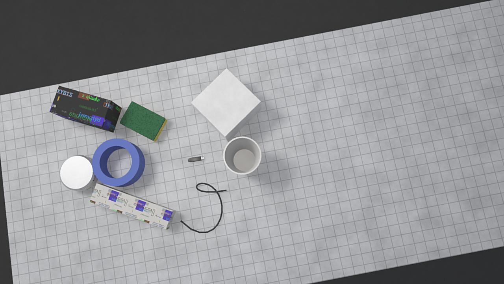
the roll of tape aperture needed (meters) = 0.119
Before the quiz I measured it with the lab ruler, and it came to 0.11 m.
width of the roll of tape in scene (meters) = 0.11
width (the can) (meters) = 0.072
